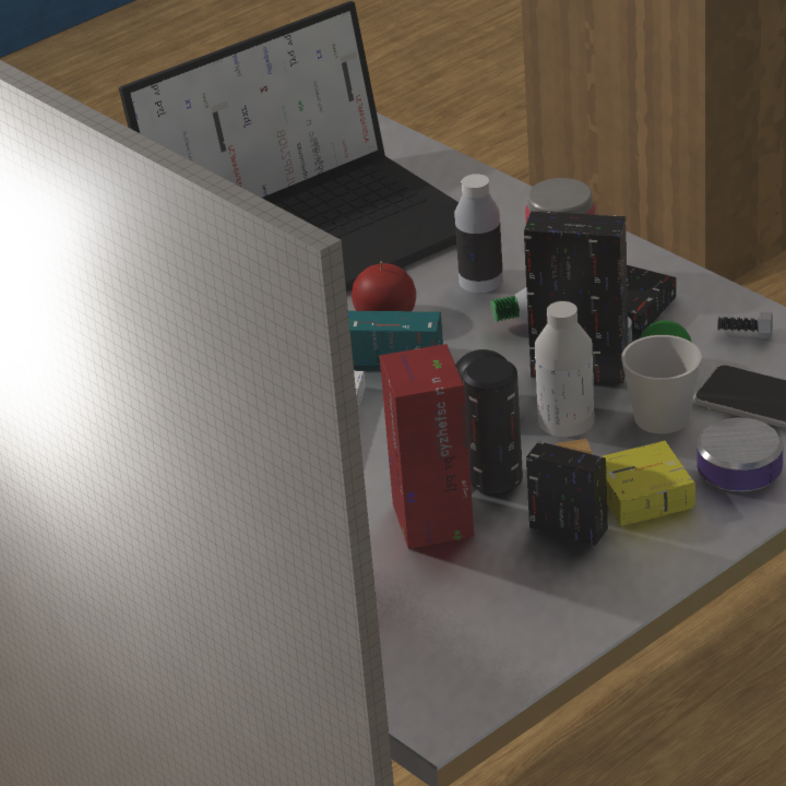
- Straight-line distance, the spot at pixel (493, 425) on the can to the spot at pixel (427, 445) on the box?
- 0.3 ft
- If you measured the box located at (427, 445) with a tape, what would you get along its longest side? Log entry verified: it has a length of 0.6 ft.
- 0.6 ft
